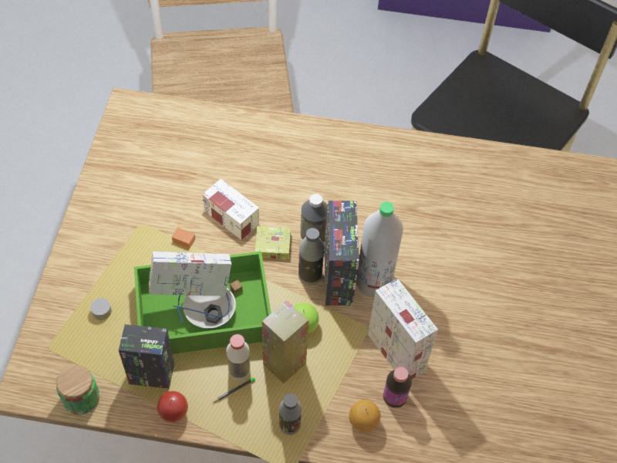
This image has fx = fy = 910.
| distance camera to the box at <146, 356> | 191 centimetres |
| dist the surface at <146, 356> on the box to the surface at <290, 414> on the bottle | 32 centimetres |
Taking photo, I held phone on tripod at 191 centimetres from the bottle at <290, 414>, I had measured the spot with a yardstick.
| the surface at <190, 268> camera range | 206 centimetres |
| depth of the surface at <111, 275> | 221 centimetres |
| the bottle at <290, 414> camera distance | 191 centimetres |
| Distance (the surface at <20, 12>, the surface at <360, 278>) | 228 centimetres |
